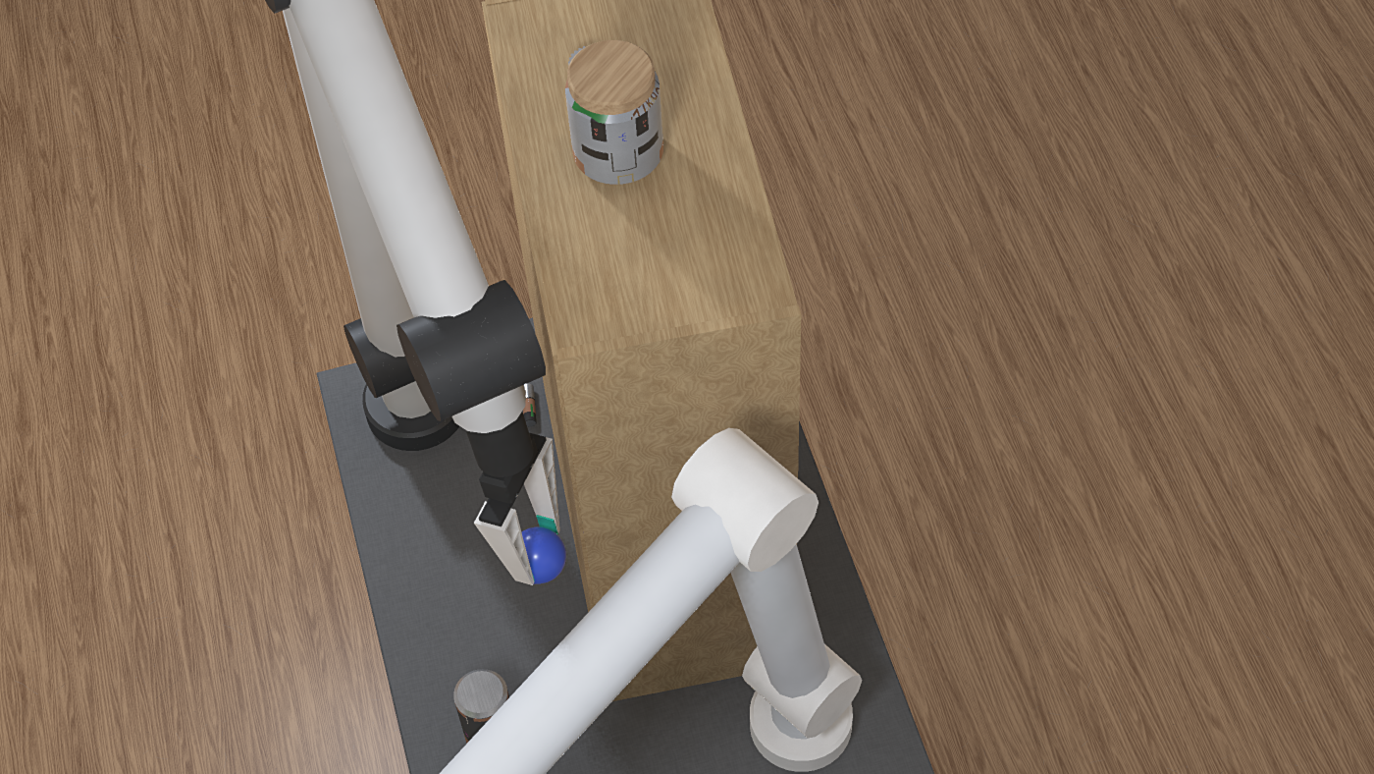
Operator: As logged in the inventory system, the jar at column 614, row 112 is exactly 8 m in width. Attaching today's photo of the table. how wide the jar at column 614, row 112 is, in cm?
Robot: That 8 m doesn't fit this picture. I'd estimate 8 cm.
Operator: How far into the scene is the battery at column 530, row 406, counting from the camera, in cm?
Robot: 239 cm
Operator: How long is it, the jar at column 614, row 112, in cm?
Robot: 12 cm
